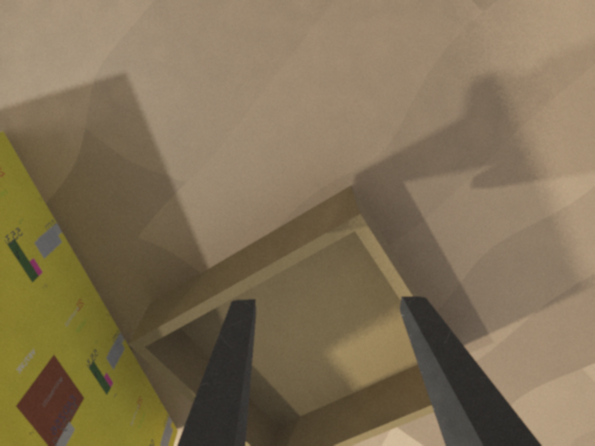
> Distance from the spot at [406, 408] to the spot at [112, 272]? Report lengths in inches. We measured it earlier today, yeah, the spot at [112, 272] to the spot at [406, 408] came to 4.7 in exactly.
4.7 in
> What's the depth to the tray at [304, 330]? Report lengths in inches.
~6.1 in
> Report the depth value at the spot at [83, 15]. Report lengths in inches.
~4.4 in
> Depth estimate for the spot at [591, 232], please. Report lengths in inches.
~5.5 in
